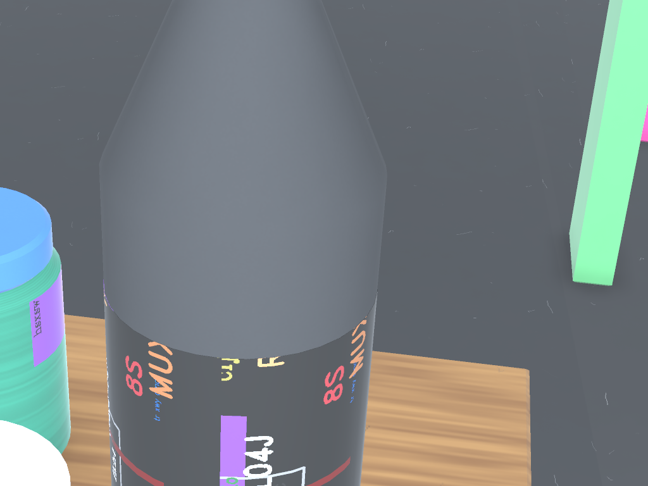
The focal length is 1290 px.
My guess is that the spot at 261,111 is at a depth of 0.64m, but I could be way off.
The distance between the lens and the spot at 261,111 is 0.305m.
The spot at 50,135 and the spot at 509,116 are 0.806m apart.
